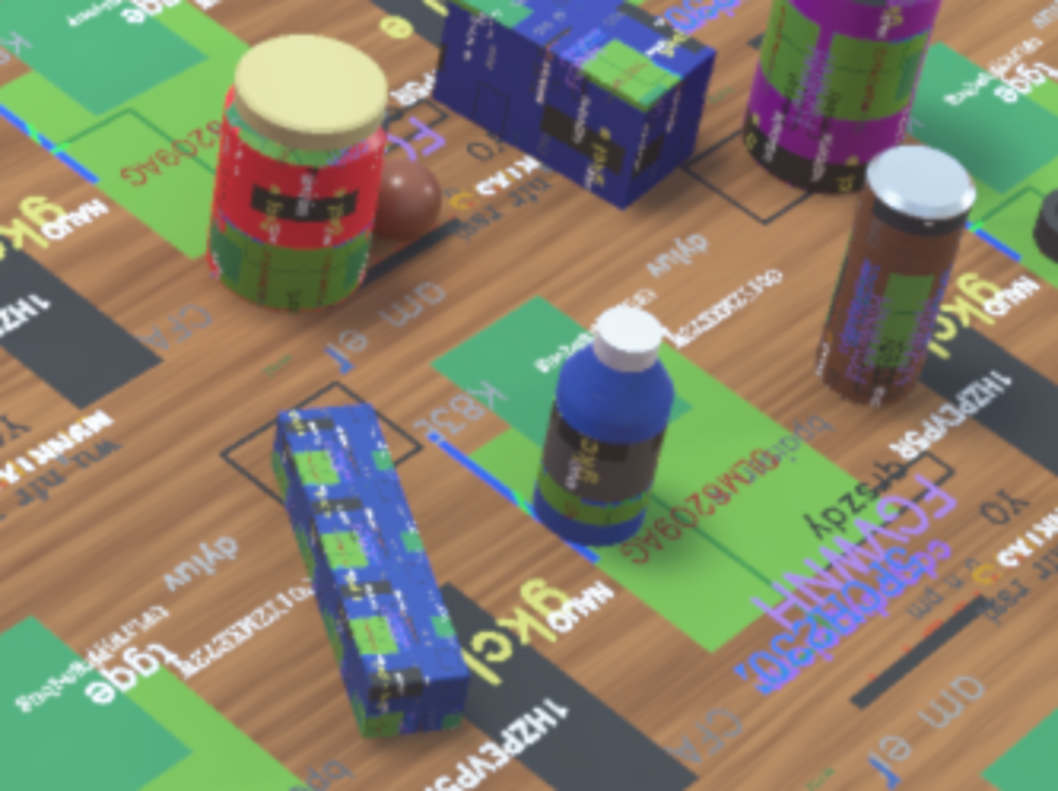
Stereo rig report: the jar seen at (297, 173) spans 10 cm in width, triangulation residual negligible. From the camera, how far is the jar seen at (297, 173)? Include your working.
Real size ≈ 10.0 cm (given)
Opposite edges: (218, 160), (375, 186)
Apparent size = √((375 − 218)² + (186 − 160)²) = 159 px
Focal length ≈ 3630 px
Depth = focal length × real size / apparent size = 3630 × 10.0 / 159 = 228.3 cm
